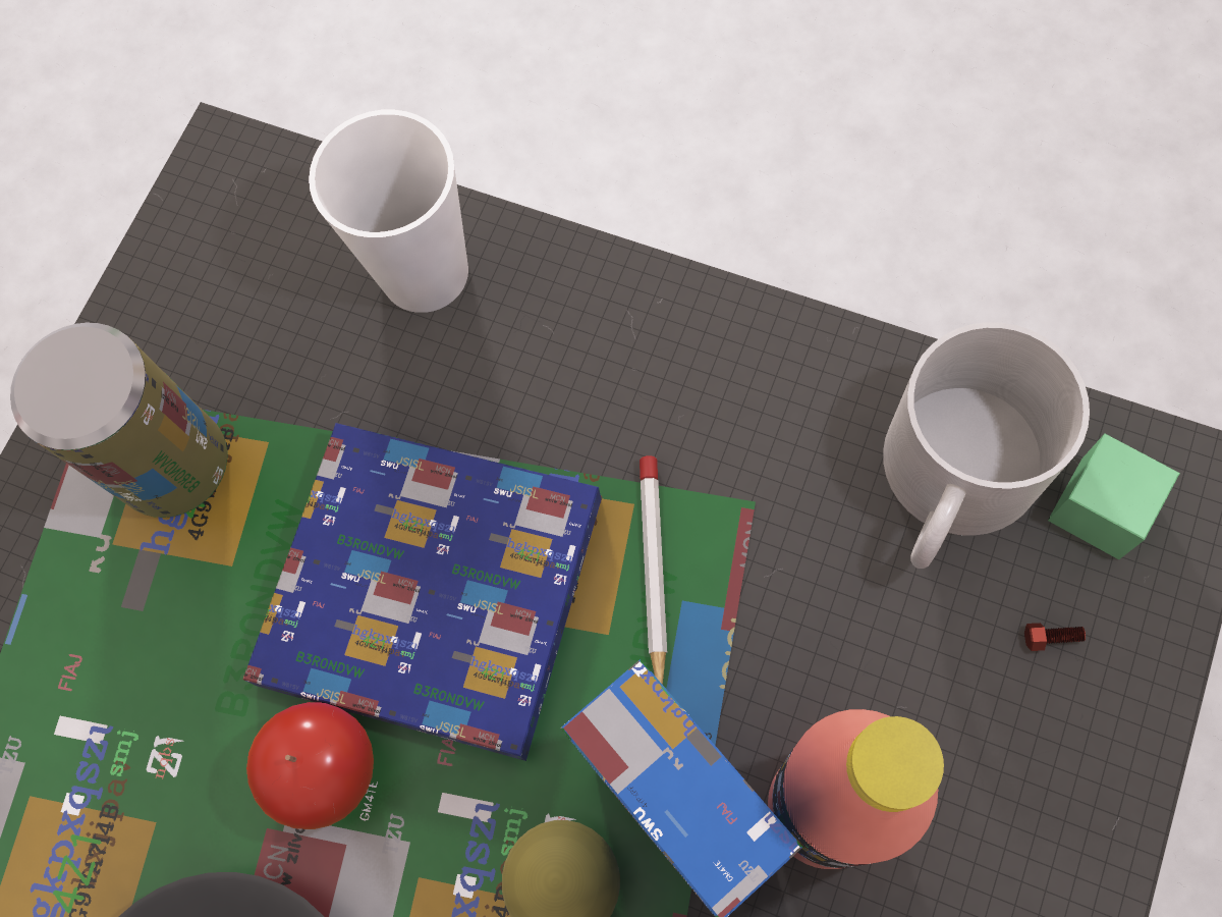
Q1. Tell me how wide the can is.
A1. 0.062 m

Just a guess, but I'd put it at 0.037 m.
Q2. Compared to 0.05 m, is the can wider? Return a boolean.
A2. true

